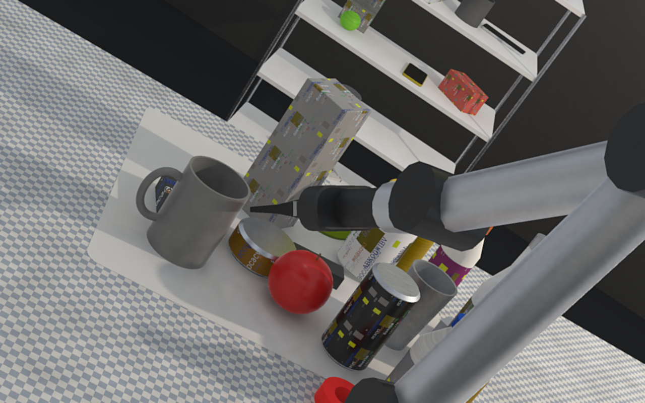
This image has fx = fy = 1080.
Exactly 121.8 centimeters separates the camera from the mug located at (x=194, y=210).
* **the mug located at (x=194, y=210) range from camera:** 121.8 centimeters
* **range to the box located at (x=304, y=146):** 139 centimeters
